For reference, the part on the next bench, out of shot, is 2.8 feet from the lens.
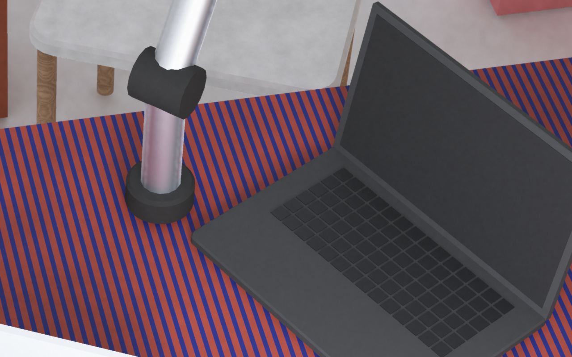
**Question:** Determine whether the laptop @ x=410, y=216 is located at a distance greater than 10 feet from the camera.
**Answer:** No.

